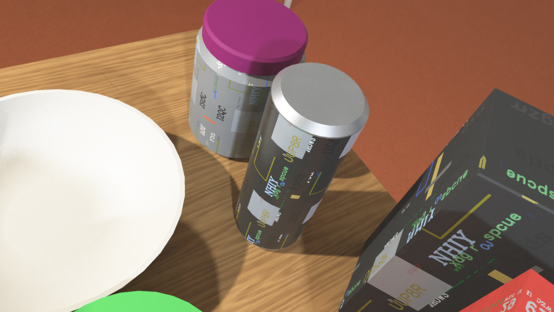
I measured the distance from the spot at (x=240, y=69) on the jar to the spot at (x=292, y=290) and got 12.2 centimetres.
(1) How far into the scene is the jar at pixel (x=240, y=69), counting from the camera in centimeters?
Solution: about 22.6 centimetres
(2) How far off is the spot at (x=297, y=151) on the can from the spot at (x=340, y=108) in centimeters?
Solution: about 2.5 centimetres
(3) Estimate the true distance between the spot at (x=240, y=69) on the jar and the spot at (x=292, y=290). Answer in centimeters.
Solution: 12.2 centimetres
